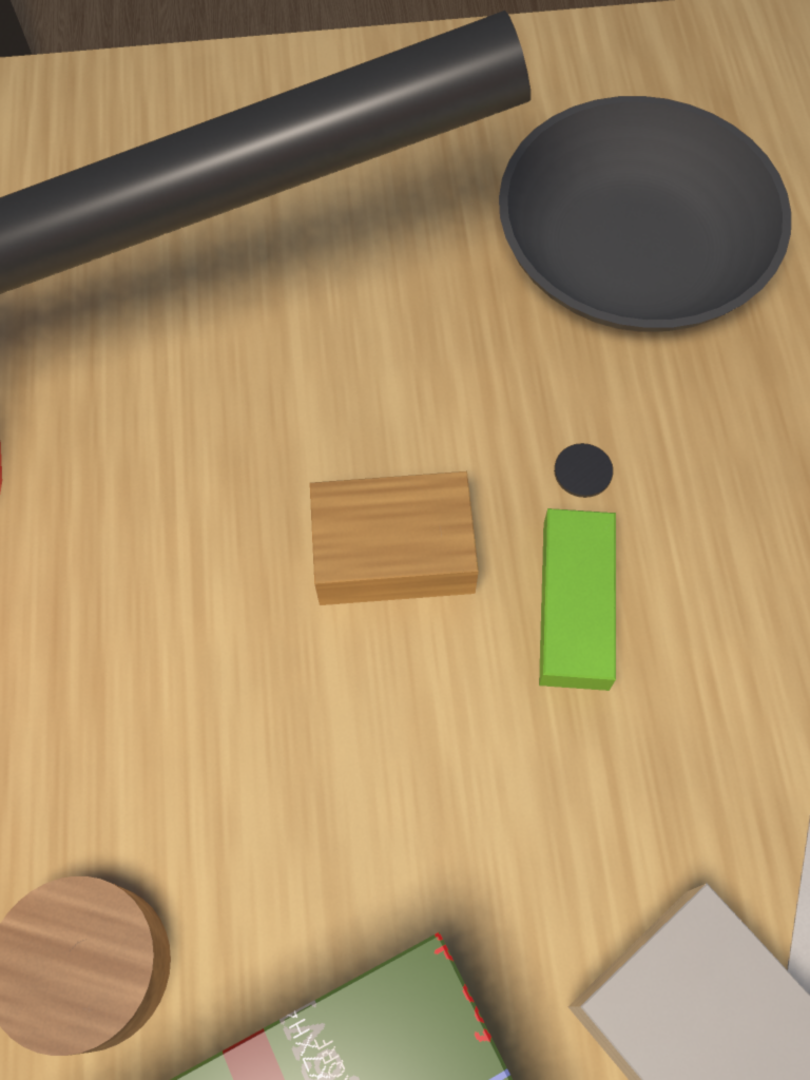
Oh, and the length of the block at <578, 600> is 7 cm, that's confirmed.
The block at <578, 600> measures 3 cm across.
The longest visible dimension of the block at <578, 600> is 7 cm.
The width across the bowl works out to 13 cm.
